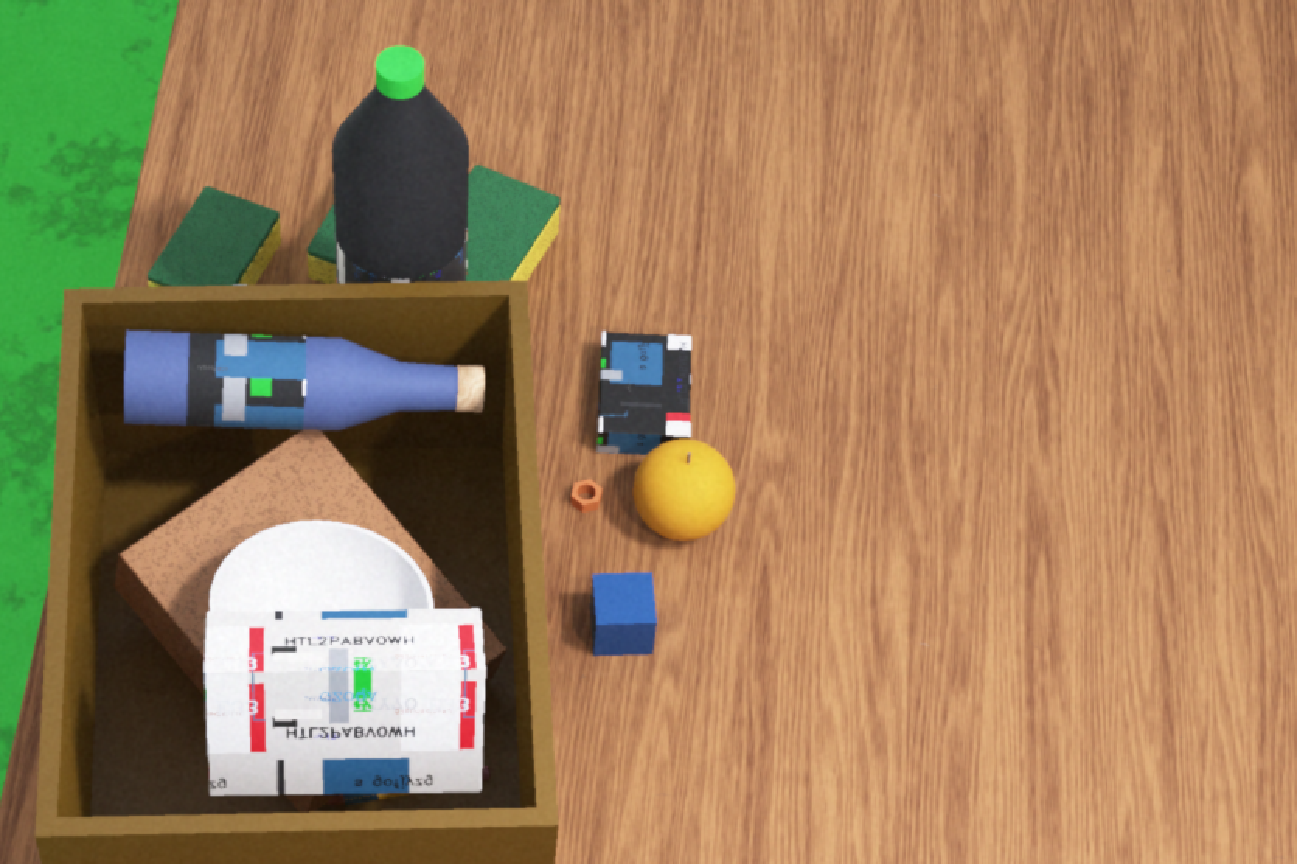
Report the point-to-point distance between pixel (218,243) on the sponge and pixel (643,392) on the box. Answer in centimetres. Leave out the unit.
33
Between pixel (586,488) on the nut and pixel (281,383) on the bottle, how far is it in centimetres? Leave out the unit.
26
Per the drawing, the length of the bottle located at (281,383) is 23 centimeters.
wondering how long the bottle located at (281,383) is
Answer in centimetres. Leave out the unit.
23
